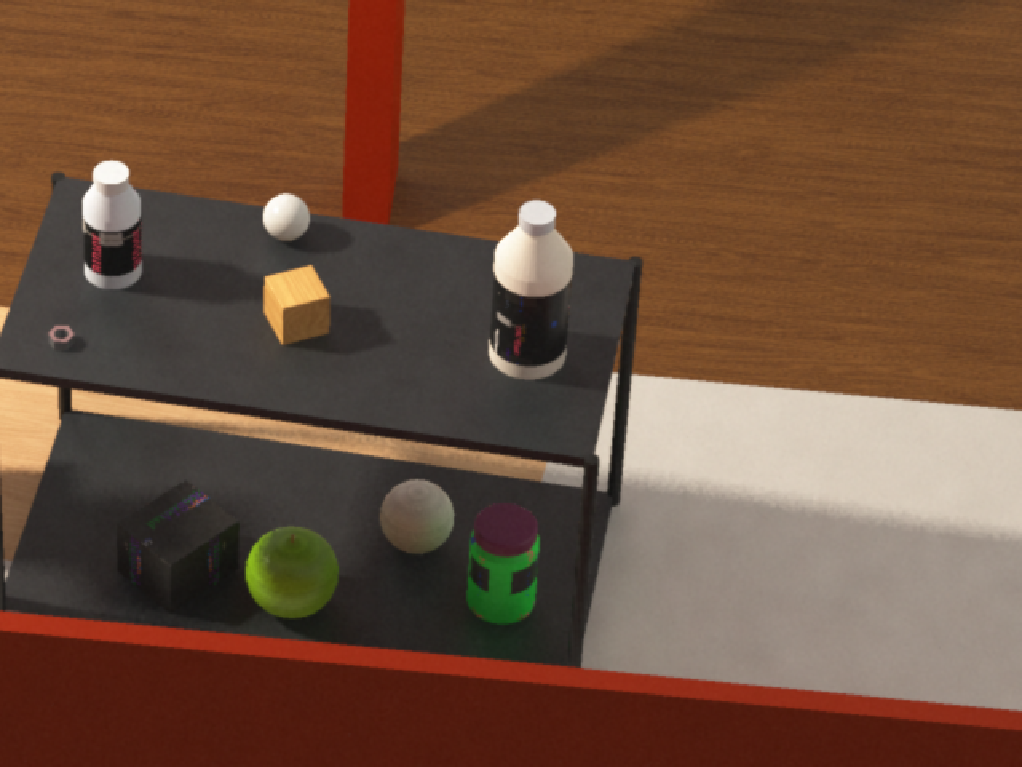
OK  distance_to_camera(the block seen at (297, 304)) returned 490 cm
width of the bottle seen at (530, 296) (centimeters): 8
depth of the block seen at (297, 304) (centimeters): 490
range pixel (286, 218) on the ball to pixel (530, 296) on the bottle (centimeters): 36
